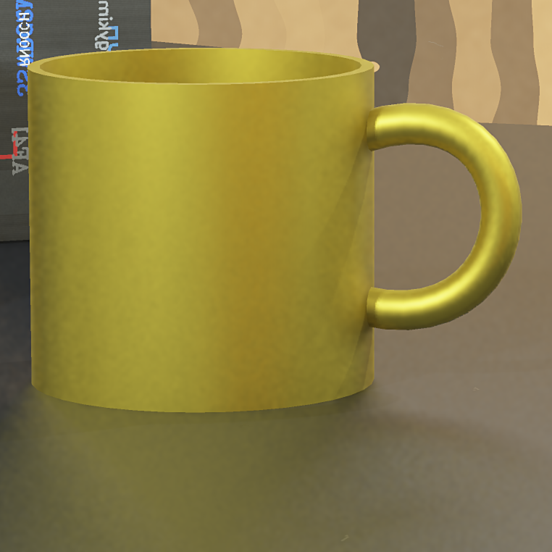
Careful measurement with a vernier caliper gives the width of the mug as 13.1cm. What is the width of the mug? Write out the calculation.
Actual size = 13.1 cm (given)
There's nothing to calculate: the width is 13.1 cm.
